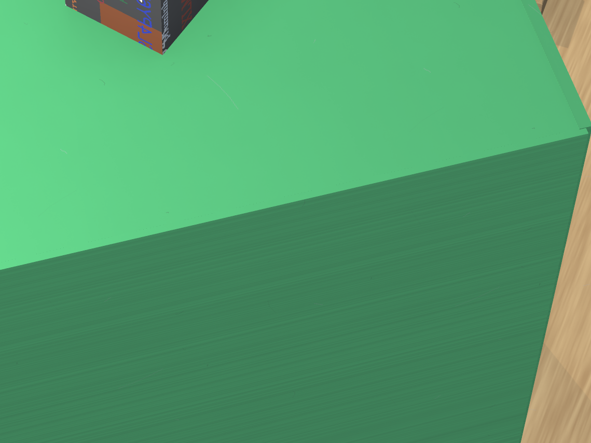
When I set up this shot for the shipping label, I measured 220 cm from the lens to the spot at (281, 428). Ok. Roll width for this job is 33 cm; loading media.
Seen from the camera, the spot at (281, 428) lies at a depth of 220 cm.
